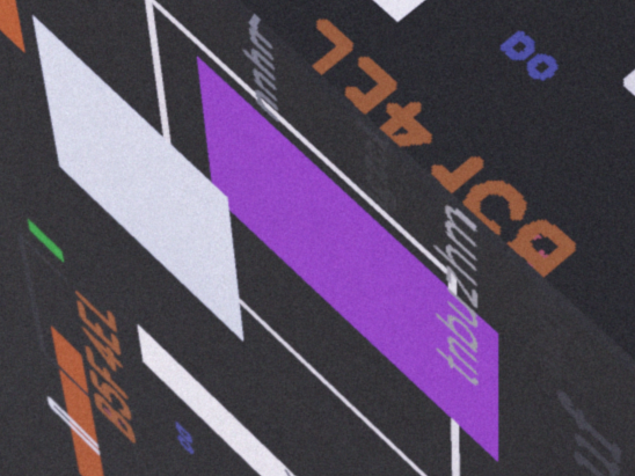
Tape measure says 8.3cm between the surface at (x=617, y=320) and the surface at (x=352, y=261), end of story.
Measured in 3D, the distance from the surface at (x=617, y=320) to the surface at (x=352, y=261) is 8.3cm.
